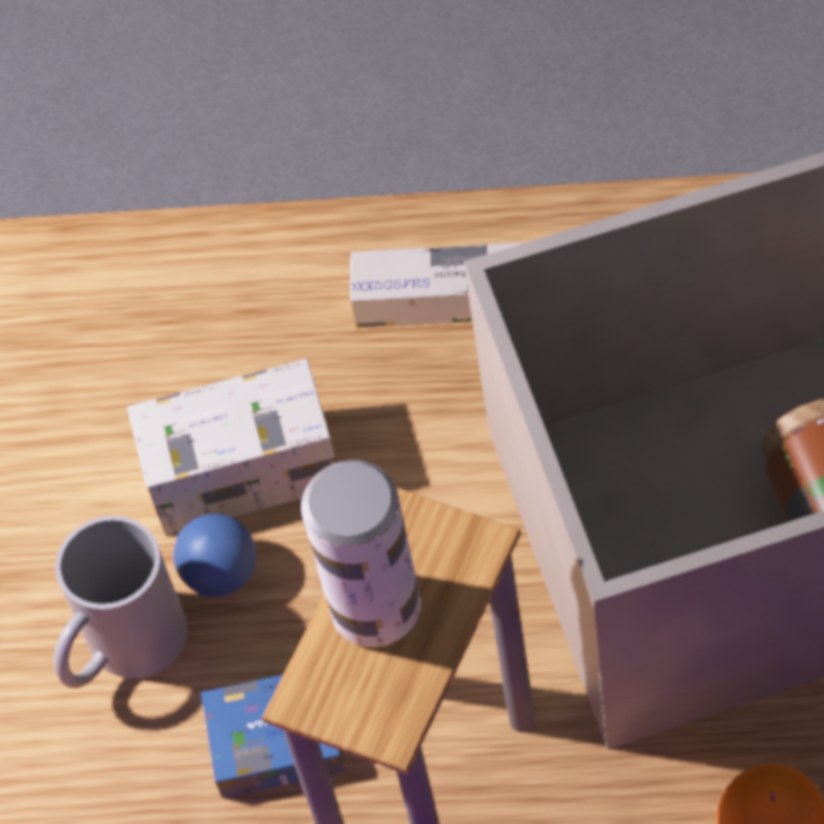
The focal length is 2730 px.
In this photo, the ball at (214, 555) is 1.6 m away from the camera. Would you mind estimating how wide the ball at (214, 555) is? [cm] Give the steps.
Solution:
Distance from the camera = 160.0 cm (given)
Endpoints: (174, 555), (255, 555)
Span in pixels = 255 − 174 = 81 px
Actual span = distance from the camera × span in pixels / focal length = 160.0 × 81 / 2730 = 4.7 cm
